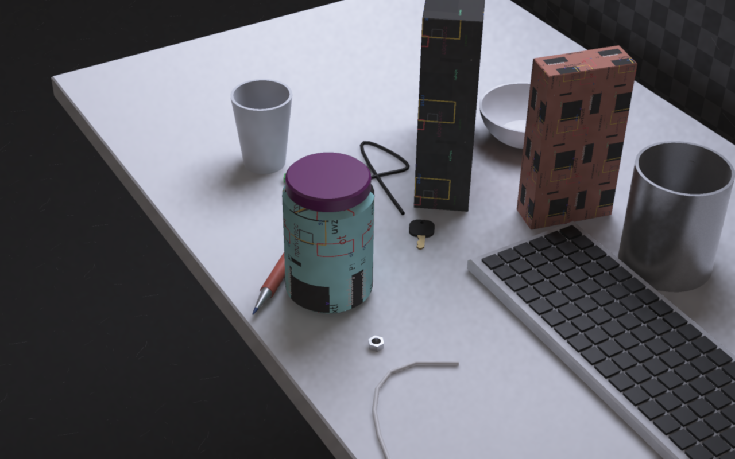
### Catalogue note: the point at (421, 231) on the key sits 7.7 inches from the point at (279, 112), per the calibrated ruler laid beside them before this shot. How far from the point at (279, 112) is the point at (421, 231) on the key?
I get 7.7 inches.

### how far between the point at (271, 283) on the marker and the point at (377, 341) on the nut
4.8 inches

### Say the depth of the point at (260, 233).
47.6 inches.

